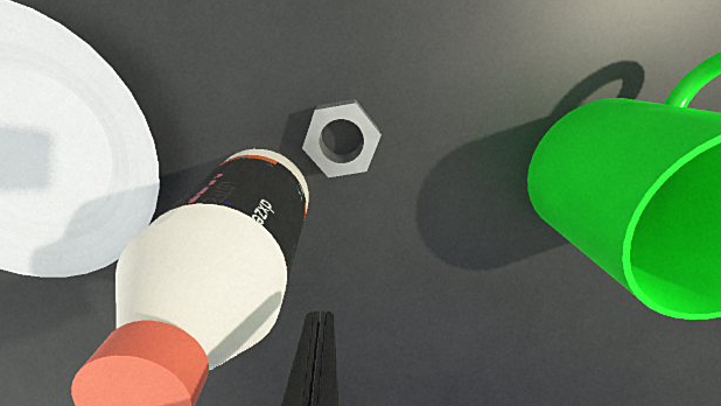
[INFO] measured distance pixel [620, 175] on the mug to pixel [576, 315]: 6.2 inches
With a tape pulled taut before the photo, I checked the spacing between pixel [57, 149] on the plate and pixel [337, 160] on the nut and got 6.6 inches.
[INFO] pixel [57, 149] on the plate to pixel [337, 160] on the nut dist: 6.6 inches
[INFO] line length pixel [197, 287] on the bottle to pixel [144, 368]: 1.1 inches
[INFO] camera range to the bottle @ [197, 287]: 4.5 inches
